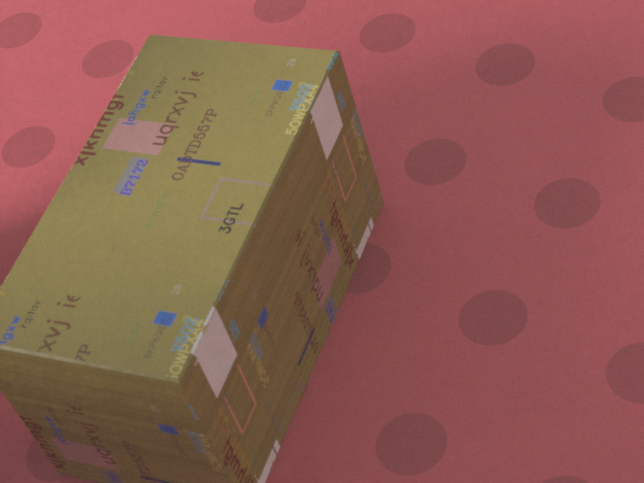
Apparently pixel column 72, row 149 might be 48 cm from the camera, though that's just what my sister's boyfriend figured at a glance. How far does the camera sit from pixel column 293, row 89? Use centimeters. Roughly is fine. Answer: 45
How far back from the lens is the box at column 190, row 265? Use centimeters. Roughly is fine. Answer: 41
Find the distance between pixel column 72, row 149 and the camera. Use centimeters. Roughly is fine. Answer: 56
